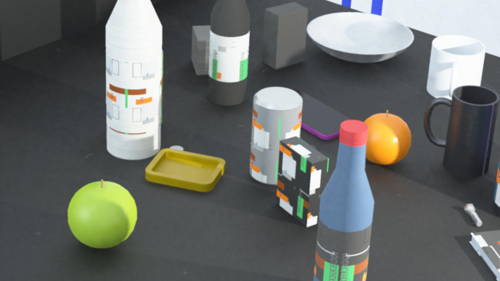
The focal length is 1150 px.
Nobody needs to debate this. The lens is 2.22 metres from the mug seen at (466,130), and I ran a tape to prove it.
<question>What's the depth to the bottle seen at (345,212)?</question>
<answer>1.75 metres</answer>
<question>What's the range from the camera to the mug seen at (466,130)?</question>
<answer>2.22 metres</answer>
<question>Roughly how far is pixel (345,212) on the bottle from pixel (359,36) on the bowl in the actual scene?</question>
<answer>1.15 metres</answer>
